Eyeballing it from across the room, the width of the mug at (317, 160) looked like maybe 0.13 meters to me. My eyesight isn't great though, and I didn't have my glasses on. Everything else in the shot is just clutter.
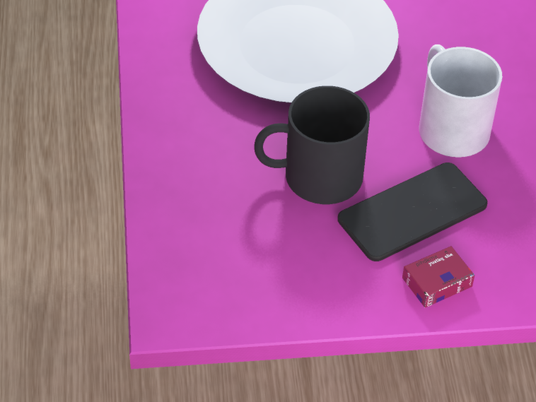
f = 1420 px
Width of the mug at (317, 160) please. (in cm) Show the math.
Depth: about 156.6 cm
Edge pixels: (287, 182), (365, 104)
Apparent span = sqrt((365 - 287)^2 + (182 - 104)^2) = 110 px
True span = depth * apparent span / focal length = 156.6 * 110 / 1420 = 12.1 cm
